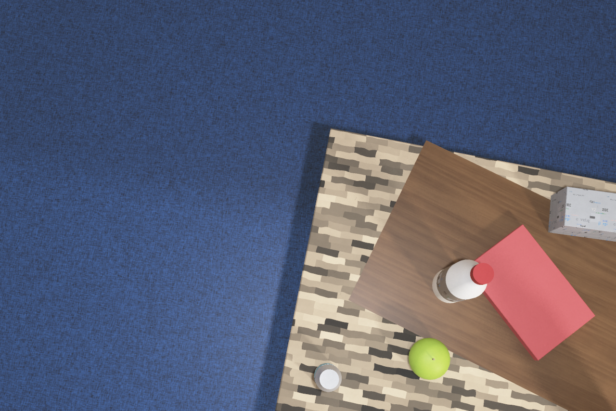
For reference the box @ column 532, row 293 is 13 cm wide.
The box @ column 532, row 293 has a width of 13 cm.
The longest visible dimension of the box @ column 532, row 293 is 19.6 cm.
